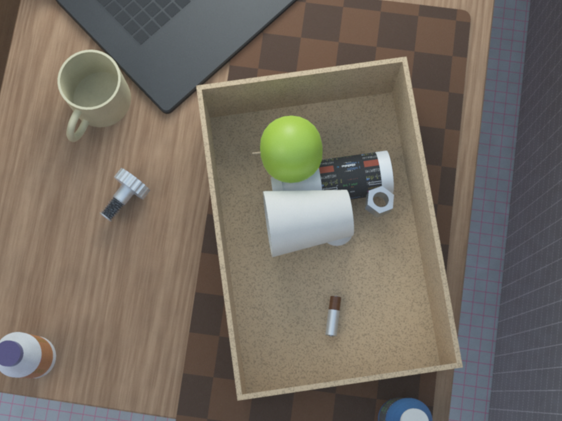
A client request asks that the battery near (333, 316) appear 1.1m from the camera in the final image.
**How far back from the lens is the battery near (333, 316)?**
approx. 1.163m

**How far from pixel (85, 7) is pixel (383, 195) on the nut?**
approx. 0.486m

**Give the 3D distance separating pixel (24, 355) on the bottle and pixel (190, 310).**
approx. 0.217m

